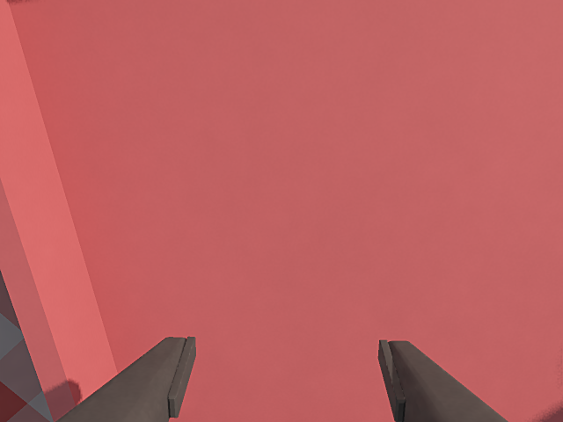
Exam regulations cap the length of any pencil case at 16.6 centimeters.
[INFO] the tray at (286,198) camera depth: 14.9 centimeters
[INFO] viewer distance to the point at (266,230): 15.3 centimeters
